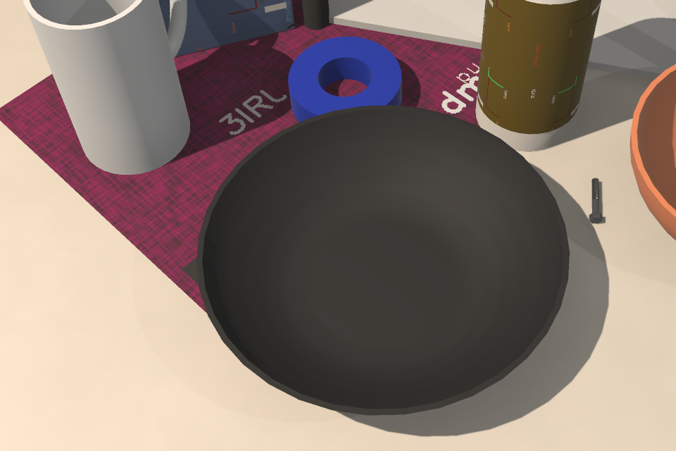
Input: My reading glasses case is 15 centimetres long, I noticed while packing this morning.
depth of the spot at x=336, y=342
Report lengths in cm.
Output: 50.5
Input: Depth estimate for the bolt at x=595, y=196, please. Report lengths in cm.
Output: 54.9
